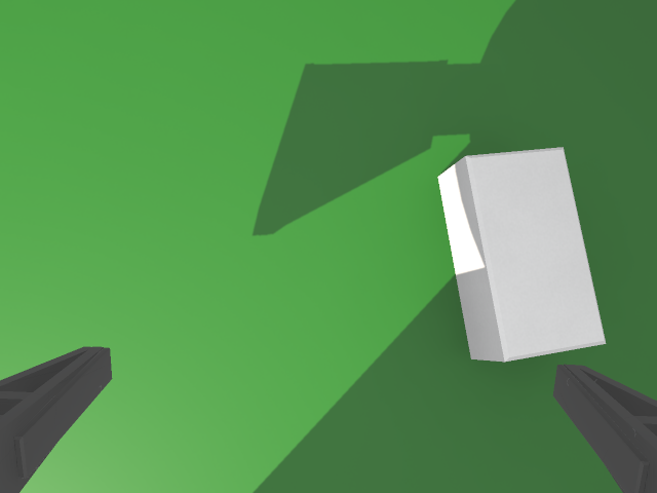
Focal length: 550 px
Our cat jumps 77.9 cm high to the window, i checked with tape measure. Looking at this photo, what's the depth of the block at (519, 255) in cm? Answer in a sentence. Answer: Measured from the camera, the block at (519, 255) is 15 centimetres away.
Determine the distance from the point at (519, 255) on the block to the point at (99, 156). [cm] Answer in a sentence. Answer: As the crow flies, the point at (519, 255) on the block to the point at (99, 156) is 12.1 centimetres.
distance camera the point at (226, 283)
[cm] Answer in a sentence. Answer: The point at (226, 283) has a depth from the camera of 15.5 centimetres.
